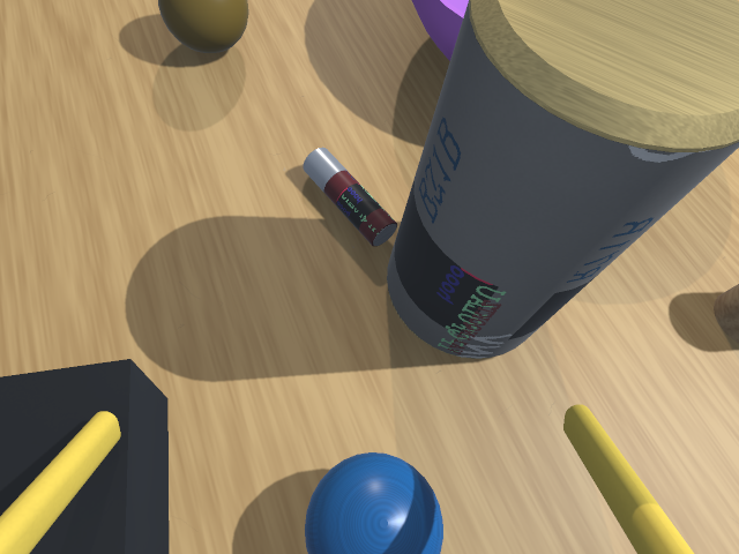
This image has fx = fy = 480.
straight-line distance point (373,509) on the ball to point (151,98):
21.3 centimetres.
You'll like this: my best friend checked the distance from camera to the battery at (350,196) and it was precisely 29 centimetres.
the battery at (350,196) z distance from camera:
29 centimetres.
